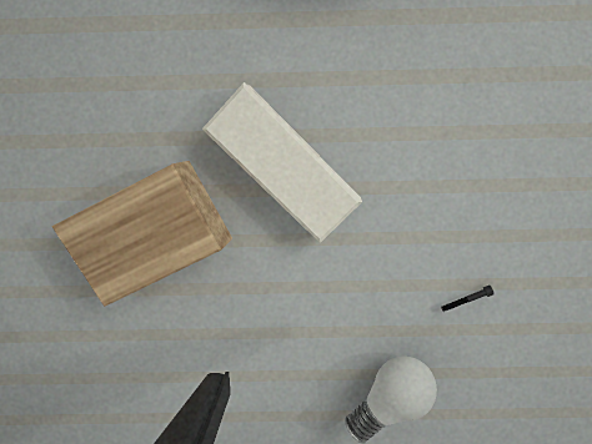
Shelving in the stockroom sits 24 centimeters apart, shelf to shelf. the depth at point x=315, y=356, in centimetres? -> 19.7 centimeters
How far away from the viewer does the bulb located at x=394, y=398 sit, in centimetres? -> 17.1 centimeters
